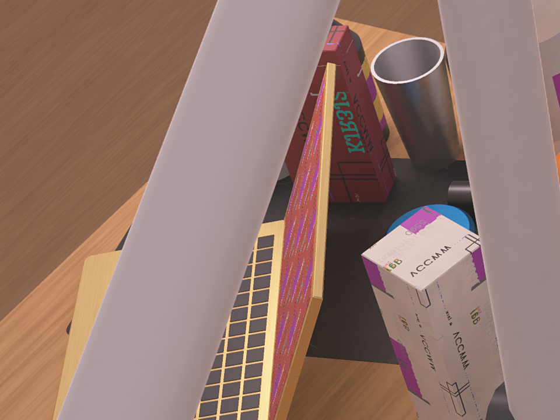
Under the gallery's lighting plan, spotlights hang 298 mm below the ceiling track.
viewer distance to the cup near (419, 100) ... 1778 mm
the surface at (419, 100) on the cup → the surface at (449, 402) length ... 377 mm
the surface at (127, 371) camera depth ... 867 mm
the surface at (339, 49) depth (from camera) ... 1722 mm
